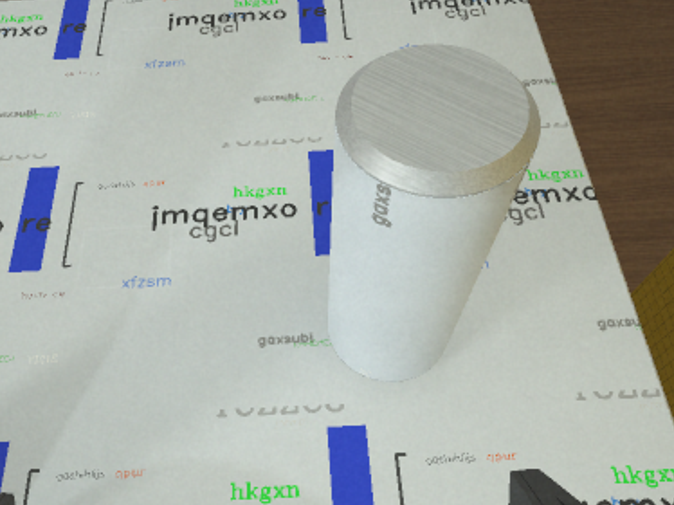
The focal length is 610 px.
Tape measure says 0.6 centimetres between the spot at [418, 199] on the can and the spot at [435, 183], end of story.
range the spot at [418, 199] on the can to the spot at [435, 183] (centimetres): 0.6
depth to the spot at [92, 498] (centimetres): 24.7
